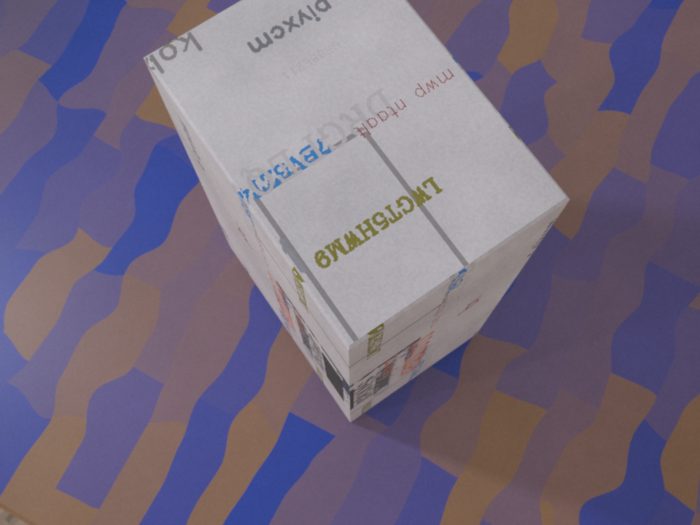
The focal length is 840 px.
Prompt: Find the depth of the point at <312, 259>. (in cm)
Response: 19.3 cm

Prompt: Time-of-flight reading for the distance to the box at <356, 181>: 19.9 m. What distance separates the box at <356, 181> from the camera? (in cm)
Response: Roughly 19.9 cm. The 19.9 m figure must have the wrong number or unit.

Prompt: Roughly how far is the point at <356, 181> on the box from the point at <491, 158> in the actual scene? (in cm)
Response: 3.3 cm

